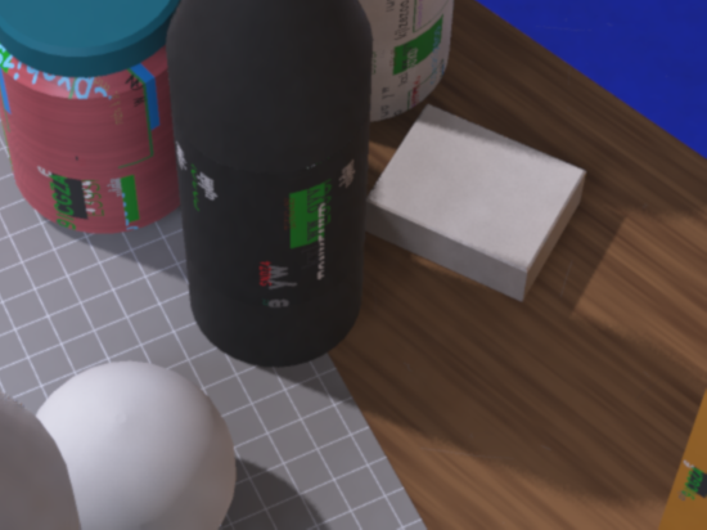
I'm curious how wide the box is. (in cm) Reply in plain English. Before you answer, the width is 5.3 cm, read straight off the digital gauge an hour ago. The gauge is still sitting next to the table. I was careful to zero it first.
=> Measured across, the box comes to 5.3 cm.
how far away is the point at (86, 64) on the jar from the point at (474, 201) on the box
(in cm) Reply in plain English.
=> Going straight from the point at (474, 201) on the box to the point at (86, 64) on the jar covers 12.5 cm.
